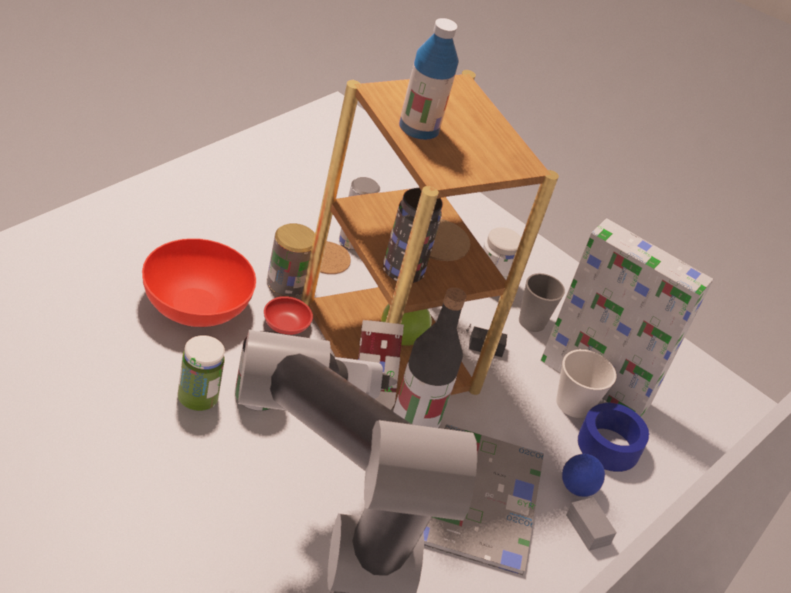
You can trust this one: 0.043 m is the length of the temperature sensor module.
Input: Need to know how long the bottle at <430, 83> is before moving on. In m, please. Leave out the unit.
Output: 0.18
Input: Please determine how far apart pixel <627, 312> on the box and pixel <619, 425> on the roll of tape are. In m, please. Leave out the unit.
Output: 0.19
